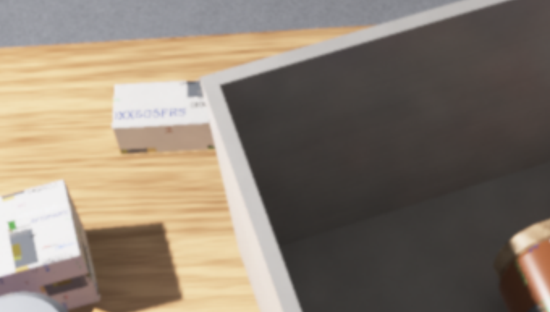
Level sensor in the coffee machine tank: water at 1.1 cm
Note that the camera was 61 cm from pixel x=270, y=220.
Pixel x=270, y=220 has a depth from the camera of 61 cm.
